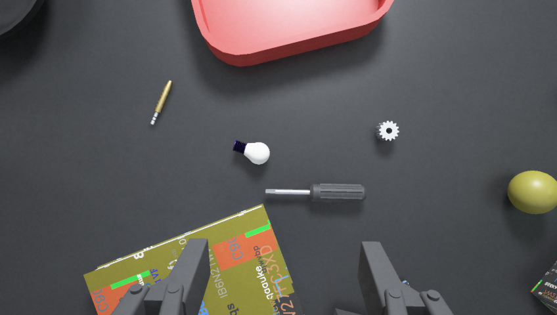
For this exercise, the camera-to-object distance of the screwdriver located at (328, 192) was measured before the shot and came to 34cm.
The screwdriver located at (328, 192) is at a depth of 34cm.
